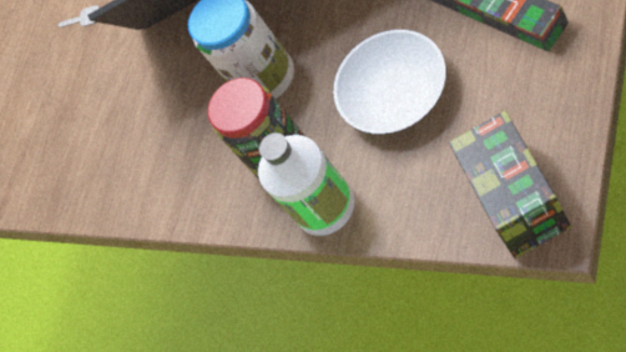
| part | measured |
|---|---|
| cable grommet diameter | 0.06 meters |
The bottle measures 0.07 meters across.
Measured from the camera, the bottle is 1.44 meters away.
